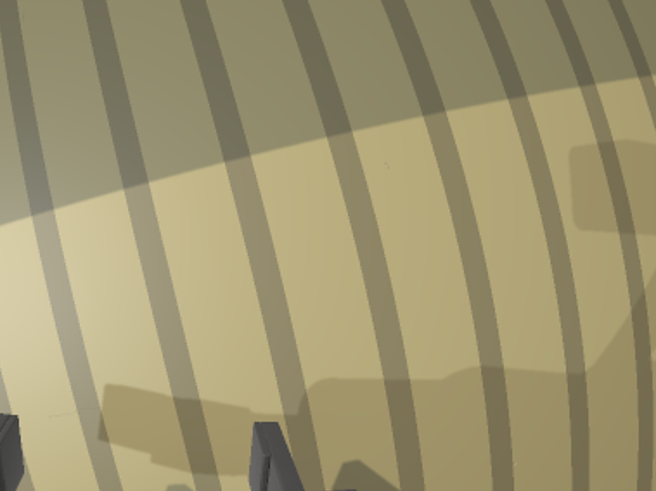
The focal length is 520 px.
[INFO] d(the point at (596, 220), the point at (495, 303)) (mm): 52
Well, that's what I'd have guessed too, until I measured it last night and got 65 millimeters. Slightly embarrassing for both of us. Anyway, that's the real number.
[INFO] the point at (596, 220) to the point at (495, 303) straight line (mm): 65
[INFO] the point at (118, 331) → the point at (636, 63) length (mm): 281
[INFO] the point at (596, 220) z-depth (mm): 225
